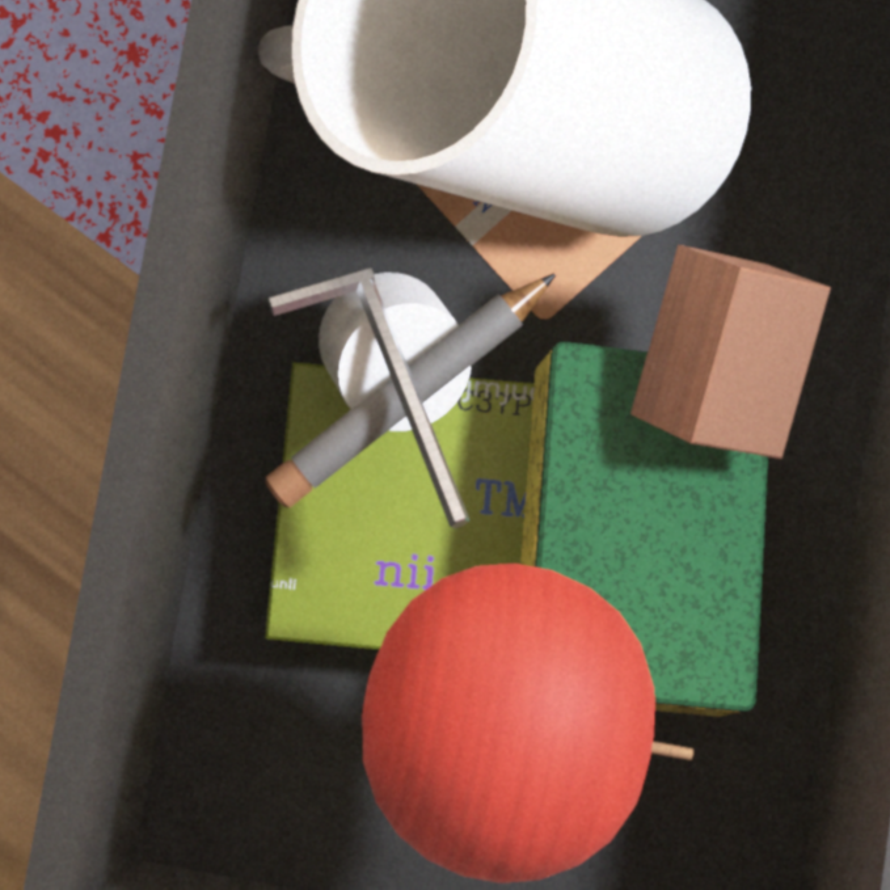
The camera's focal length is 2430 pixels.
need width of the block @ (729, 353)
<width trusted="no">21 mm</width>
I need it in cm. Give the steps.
Depth: about 59.9 cm
Edge pixels: (654, 333), (803, 374)
Size in the image = sqrt((803 - 654)^2 + (374 - 333)^2) = 155 px
Real size = depth * size in the image / focal length = 59.9 * 155 / 2430 = 3.8 cm
